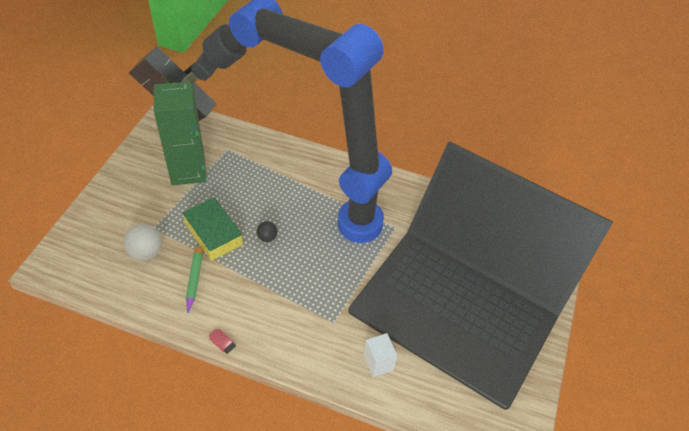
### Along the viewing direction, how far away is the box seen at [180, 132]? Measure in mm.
1209

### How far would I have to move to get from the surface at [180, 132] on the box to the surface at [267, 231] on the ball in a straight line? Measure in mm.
242

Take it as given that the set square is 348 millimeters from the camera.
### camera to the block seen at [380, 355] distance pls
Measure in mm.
1052

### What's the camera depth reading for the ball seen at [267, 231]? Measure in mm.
1215

